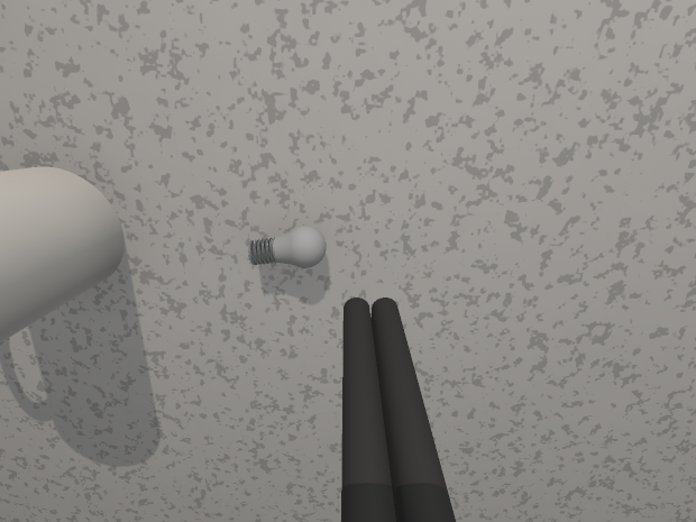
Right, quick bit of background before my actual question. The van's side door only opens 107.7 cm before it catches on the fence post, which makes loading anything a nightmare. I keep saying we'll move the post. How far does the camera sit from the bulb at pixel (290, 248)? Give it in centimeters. 21.3
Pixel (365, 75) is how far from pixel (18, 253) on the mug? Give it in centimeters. 20.2
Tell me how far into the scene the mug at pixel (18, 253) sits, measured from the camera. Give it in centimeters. 16.7
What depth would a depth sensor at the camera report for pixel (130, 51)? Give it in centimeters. 19.8
